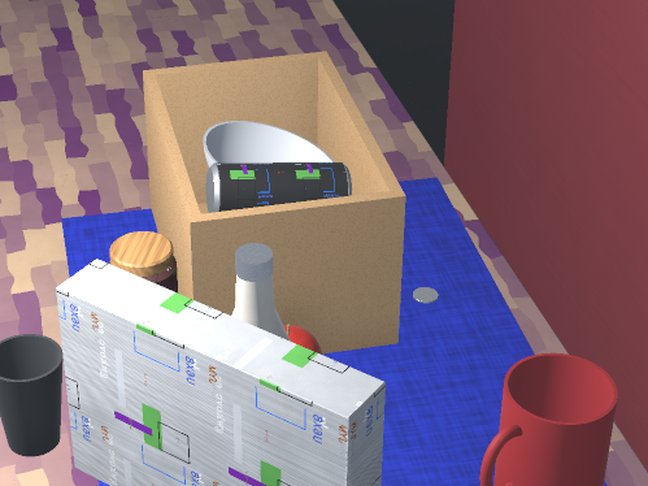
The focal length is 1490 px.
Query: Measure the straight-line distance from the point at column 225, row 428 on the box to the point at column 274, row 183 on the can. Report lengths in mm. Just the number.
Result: 322
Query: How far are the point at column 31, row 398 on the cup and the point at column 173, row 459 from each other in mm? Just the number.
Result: 146
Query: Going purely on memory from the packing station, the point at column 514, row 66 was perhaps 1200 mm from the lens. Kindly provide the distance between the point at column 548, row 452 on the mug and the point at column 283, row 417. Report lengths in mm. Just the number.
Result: 238
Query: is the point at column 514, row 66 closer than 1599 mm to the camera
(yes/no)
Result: no
